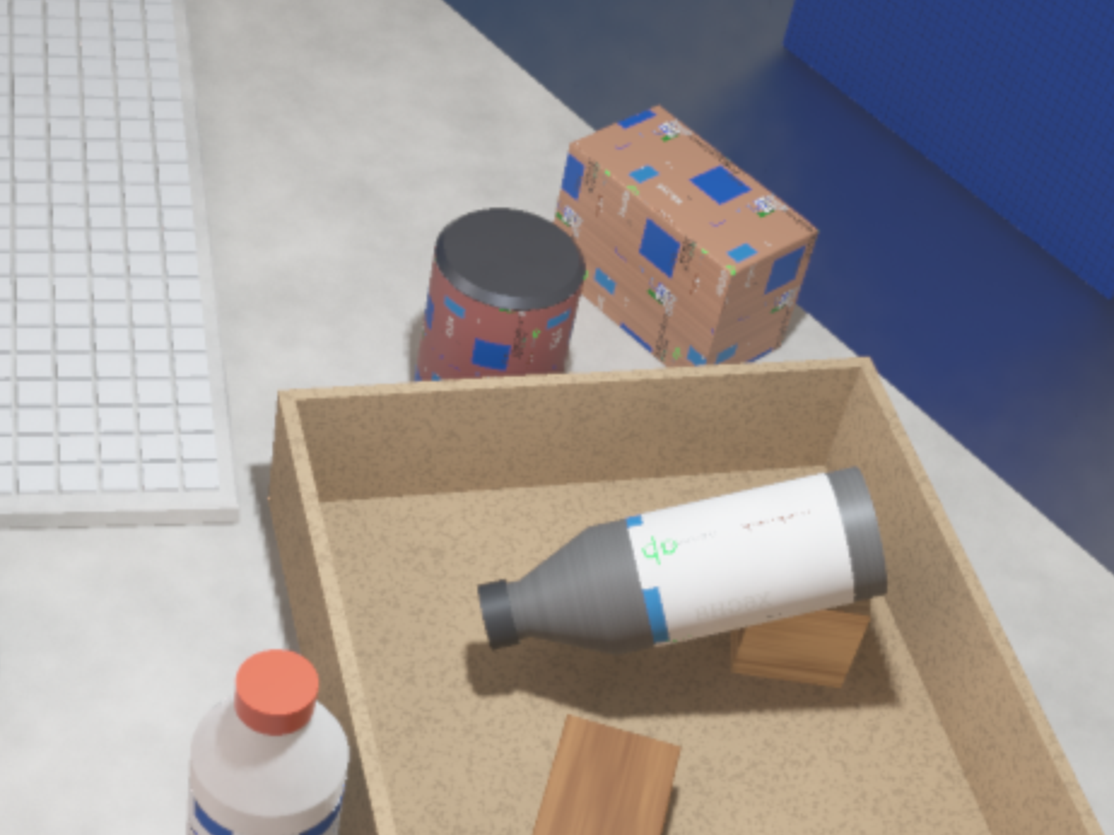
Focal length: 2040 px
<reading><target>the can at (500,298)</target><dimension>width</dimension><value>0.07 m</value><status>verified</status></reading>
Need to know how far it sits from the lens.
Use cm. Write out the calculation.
Real size: about 7.0 cm (given)
Edges: (430, 289), (575, 311)
Size in the image = sqrt((575 - 430)^2 + (311 - 289)^2) = 147 px
Depth = focal length * real size / size in the image = 2040 * 7.0 / 147 = 97.1 cm
